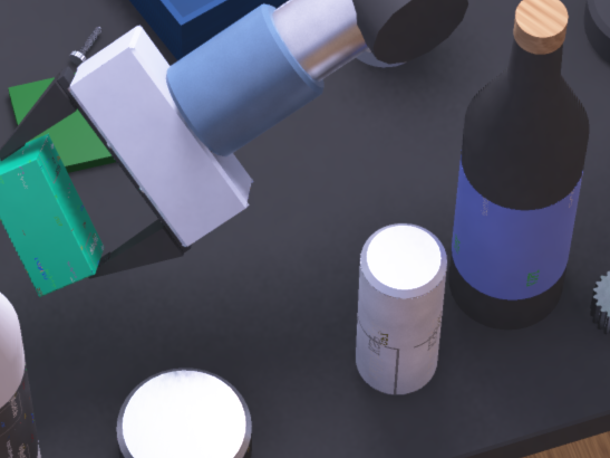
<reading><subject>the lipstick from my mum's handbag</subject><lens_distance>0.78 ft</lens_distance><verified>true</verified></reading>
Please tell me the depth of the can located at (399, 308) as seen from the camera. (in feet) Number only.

5.7

